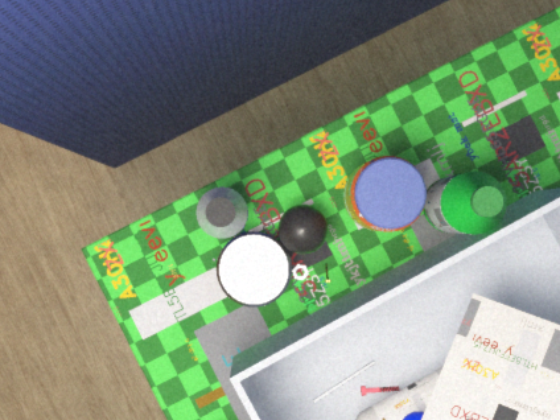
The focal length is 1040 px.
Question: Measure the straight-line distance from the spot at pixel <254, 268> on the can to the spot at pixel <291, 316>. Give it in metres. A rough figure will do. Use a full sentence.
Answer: From the spot at pixel <254, 268> on the can to the spot at pixel <291, 316> it is 0.08 metres.

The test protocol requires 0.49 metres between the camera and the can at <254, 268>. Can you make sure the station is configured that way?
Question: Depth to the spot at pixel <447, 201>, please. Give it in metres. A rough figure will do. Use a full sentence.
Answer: The spot at pixel <447, 201> is at a depth of 1.07 metres.

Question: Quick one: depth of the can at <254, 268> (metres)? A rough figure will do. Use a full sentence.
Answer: The camera sees the can at <254, 268> at a depth of 1.16 metres.

